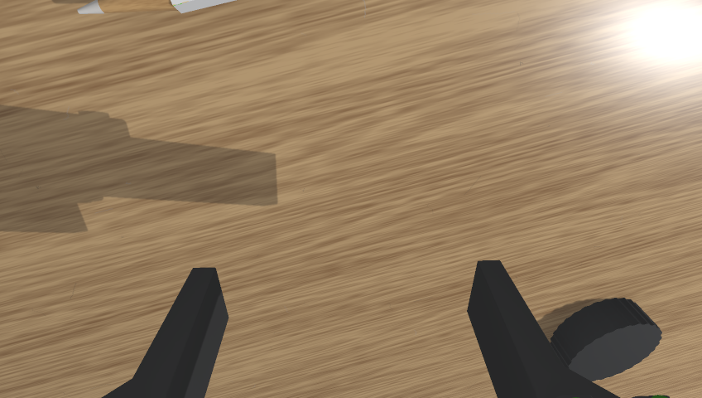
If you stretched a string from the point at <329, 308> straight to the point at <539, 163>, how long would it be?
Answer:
Close to 0.11 m.
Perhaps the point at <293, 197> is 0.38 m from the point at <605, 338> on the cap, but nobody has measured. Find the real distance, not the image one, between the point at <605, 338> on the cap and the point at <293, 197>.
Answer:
Just about 0.185 m.
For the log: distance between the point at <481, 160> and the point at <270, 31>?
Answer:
About 0.088 m.
